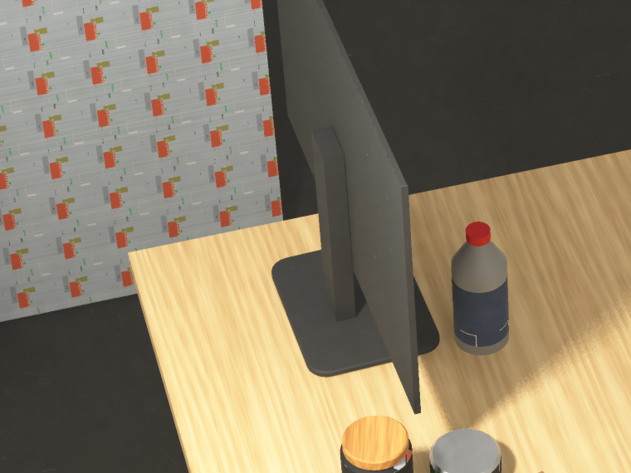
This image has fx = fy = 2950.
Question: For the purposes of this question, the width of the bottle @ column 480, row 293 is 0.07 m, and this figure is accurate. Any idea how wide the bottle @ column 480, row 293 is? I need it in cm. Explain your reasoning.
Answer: Physical span ≈ 7.0 cm (your figure)
So the width is 7.0 cm.
